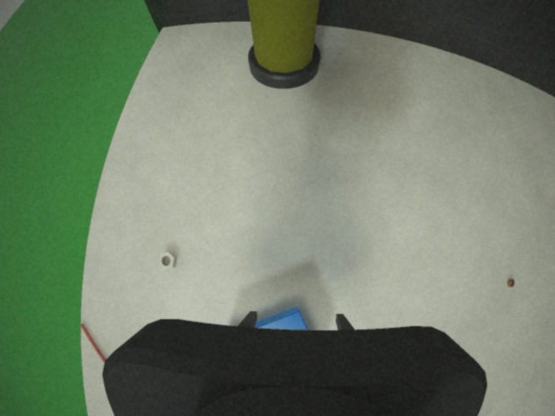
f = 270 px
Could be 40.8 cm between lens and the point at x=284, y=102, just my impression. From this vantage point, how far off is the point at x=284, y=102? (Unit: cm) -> 29.8
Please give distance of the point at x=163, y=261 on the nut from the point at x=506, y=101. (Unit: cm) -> 52.6
